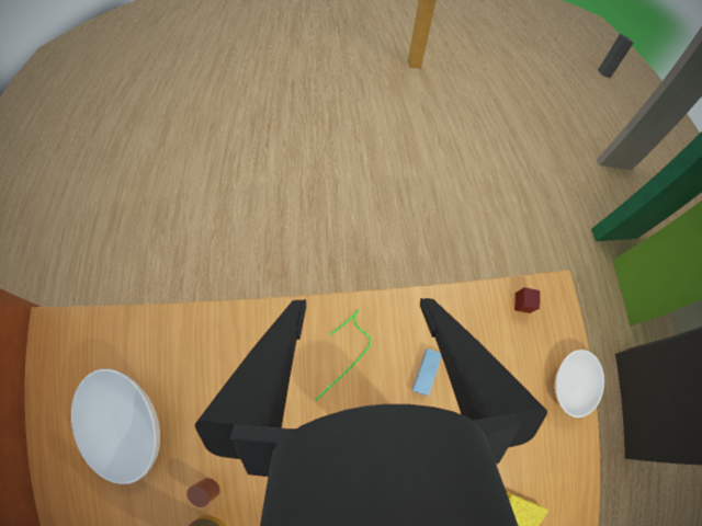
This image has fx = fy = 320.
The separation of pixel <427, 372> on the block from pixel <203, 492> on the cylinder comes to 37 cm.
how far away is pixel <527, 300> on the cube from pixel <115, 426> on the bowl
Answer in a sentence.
Going straight from pixel <115, 426> on the bowl to pixel <527, 300> on the cube covers 72 cm.
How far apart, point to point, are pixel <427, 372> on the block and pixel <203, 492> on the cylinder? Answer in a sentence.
Going straight from pixel <427, 372> on the block to pixel <203, 492> on the cylinder covers 37 cm.
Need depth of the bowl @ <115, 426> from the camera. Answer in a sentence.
The camera is separated from the bowl @ <115, 426> by 39 cm.
